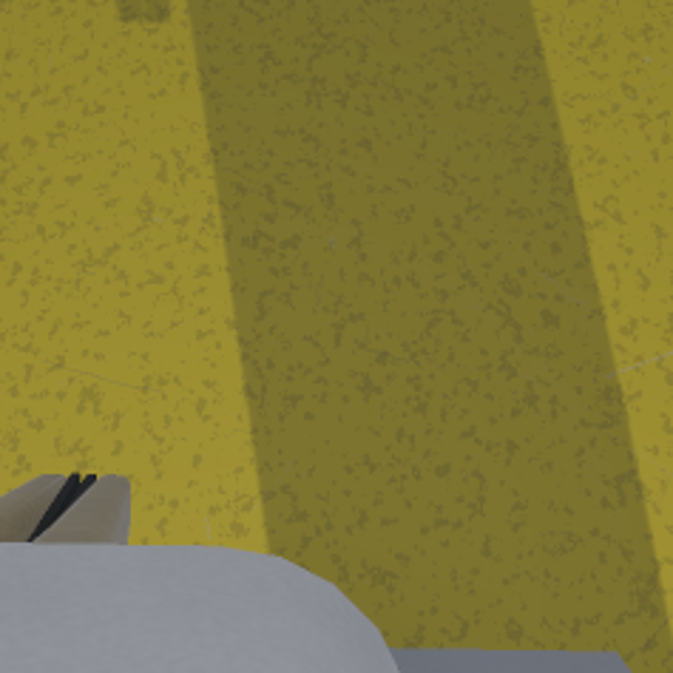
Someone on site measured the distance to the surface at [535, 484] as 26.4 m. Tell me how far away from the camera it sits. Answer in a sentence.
About 26.4 cm, going by the photo. Is 26.4 m a typo?
